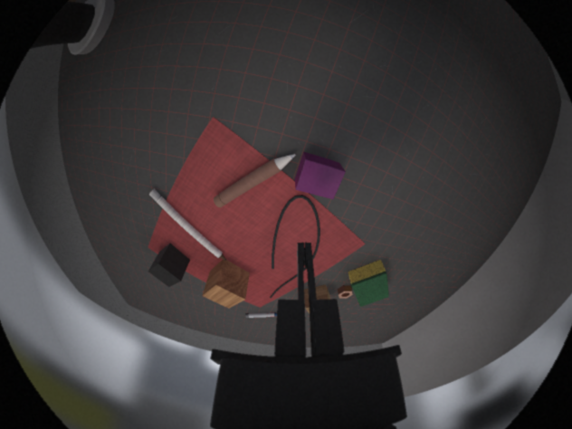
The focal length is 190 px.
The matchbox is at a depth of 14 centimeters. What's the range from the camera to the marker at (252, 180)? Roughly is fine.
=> 19 centimeters
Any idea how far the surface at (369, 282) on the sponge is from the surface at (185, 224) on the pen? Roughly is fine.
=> 29 centimeters
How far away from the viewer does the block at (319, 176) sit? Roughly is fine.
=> 17 centimeters
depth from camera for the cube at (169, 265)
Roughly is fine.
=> 24 centimeters
